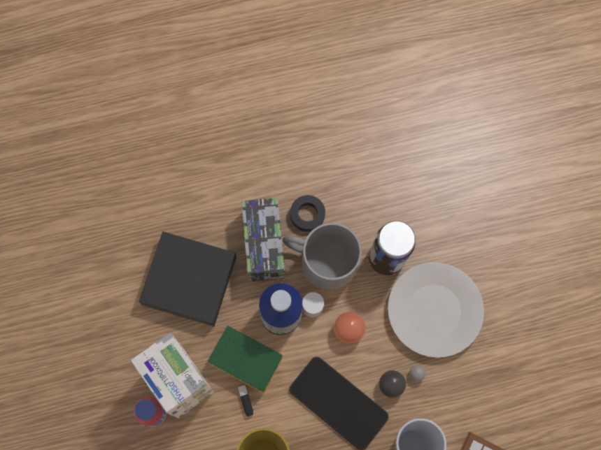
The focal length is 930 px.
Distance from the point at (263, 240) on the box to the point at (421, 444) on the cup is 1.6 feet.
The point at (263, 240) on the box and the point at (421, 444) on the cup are 1.6 feet apart.
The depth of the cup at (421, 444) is 5.8 feet.
